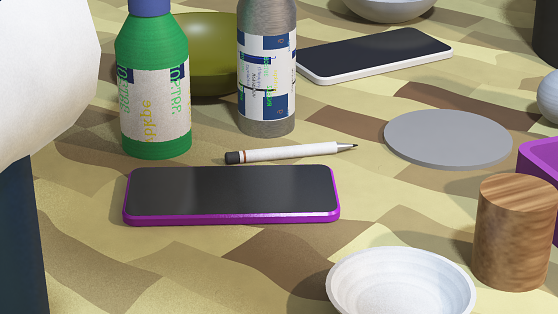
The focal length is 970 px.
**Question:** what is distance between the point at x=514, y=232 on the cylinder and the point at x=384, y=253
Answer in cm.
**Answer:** 7.7 cm

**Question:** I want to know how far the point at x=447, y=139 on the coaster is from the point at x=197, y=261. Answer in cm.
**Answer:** 24 cm

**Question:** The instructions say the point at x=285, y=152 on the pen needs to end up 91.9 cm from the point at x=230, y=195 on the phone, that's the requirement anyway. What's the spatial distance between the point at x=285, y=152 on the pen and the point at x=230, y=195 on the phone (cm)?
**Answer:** 7.6 cm

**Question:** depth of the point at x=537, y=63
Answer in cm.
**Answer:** 88.5 cm

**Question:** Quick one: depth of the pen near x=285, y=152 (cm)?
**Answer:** 71.2 cm

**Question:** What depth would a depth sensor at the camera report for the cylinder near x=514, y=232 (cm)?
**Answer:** 55.3 cm

